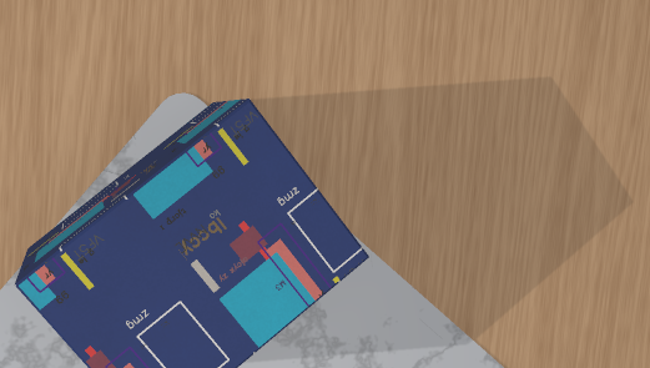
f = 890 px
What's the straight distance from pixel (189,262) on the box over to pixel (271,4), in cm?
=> 13
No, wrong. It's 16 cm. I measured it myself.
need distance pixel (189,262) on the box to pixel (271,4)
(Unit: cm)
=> 16
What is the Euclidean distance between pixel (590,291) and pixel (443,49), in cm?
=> 16
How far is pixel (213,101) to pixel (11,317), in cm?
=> 14
